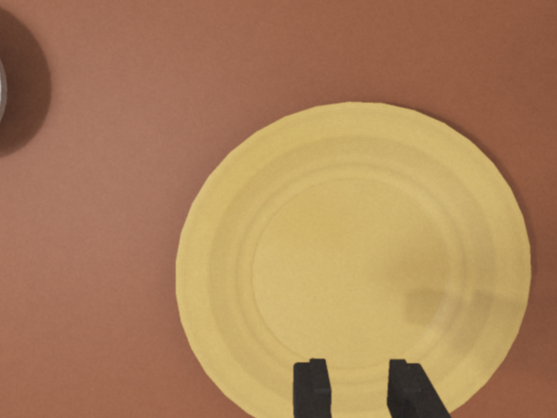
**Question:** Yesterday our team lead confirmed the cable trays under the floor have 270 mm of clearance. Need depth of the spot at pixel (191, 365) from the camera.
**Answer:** 303 mm.

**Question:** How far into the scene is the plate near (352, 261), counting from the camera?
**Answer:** 286 mm.

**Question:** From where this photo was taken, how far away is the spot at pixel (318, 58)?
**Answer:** 268 mm.

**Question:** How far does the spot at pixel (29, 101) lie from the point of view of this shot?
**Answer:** 273 mm.

